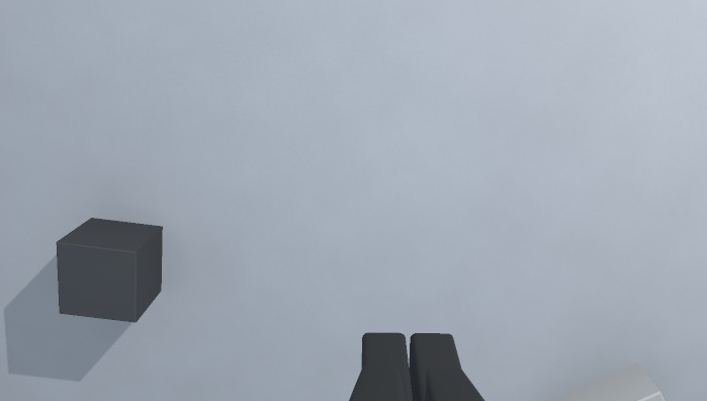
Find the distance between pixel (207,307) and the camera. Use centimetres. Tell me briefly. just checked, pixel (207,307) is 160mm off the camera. 16 cm.
